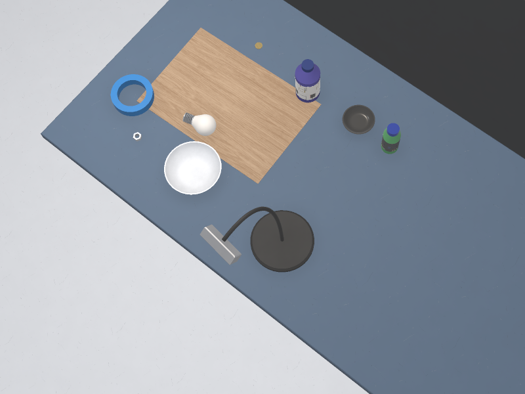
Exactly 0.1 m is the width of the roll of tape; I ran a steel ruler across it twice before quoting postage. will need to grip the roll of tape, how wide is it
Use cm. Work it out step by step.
Real size = 10.0 cm (your figure)
There's nothing to calculate: the width is 10.0 cm.
